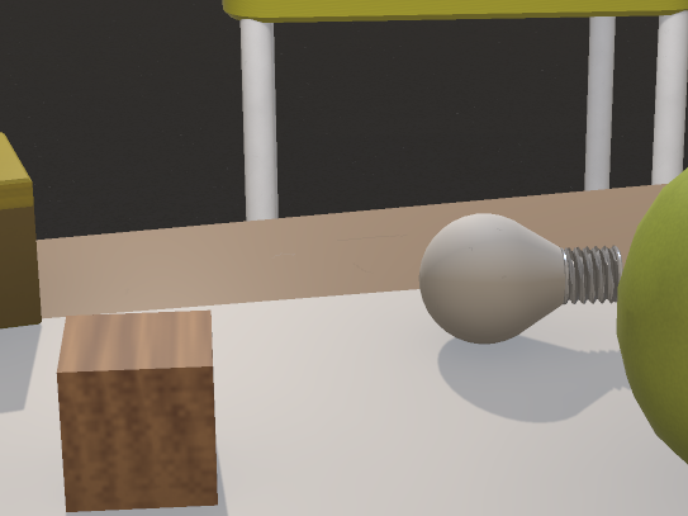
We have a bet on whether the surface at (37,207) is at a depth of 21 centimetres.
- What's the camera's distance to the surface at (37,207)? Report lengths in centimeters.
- 257.9 centimetres
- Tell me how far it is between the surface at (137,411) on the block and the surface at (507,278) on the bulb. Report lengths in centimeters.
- 10.6 centimetres
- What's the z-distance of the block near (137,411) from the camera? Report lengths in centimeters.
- 36.5 centimetres
